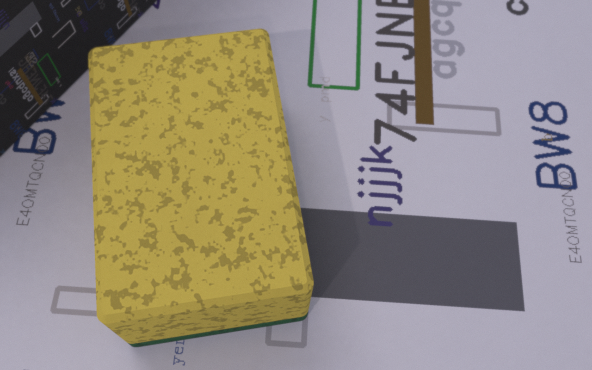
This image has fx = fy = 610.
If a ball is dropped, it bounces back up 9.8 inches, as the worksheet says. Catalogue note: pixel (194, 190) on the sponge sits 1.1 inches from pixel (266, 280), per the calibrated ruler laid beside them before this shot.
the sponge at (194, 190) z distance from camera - 5.7 inches.
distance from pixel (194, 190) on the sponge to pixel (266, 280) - 1.1 inches.
